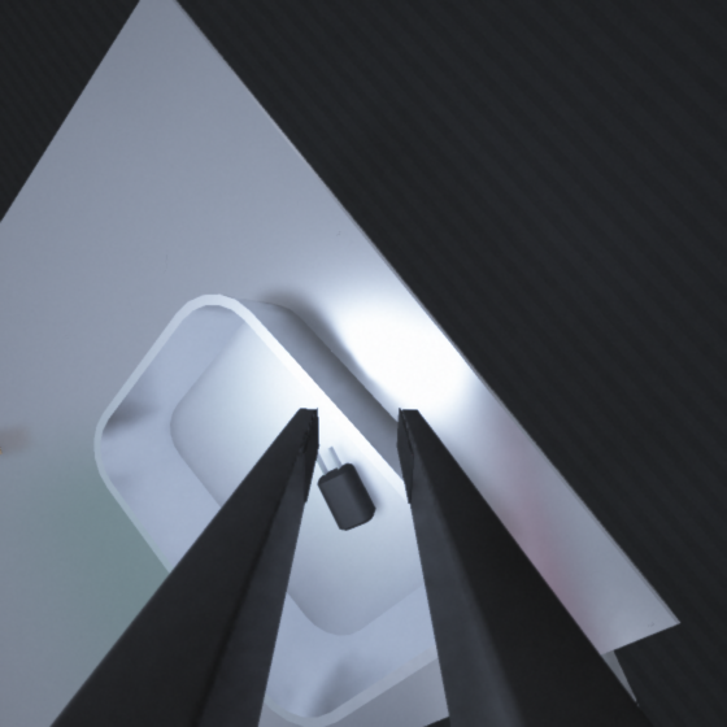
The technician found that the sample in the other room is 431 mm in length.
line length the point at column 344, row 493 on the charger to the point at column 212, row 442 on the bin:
133 mm
